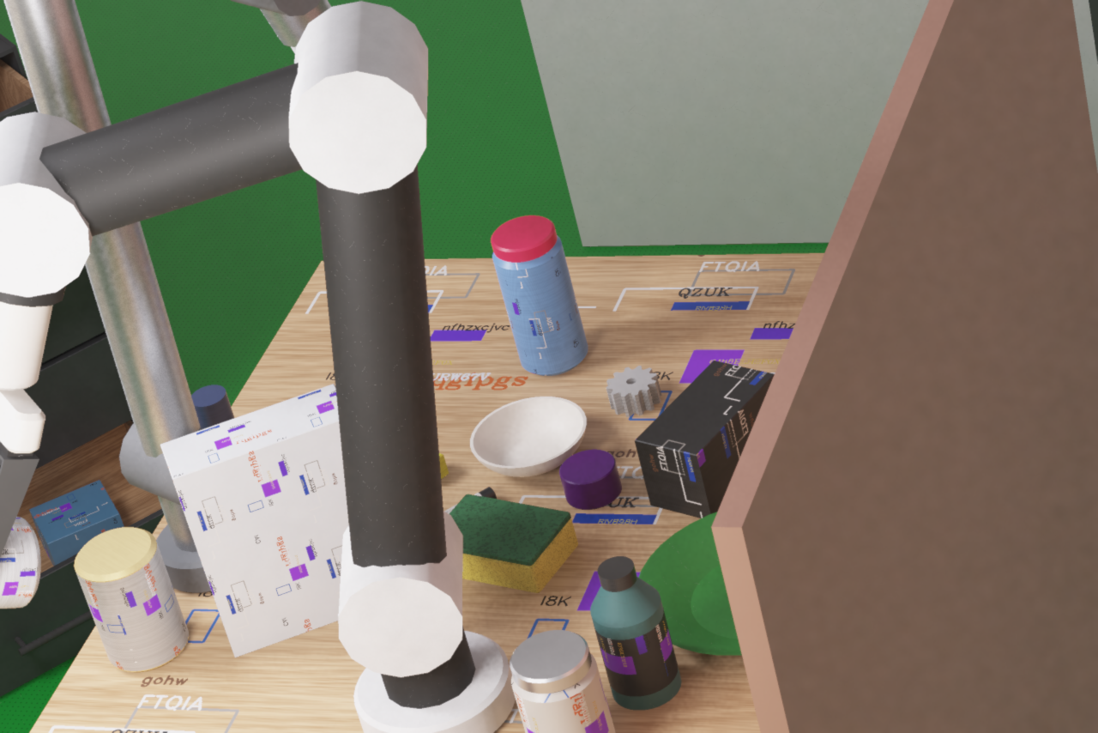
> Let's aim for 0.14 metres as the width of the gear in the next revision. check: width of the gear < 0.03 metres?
No.
